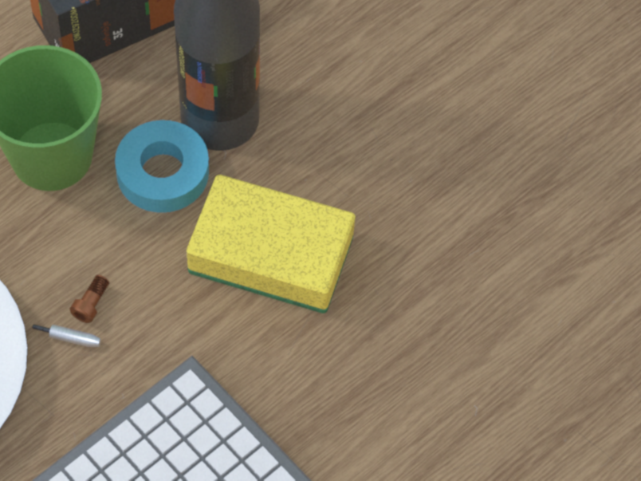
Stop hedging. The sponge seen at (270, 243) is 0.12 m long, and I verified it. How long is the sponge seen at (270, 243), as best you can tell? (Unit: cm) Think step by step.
Physical size ~ 12.0 cm (from the question)
There's nothing to calculate: the length is 12.0 cm.
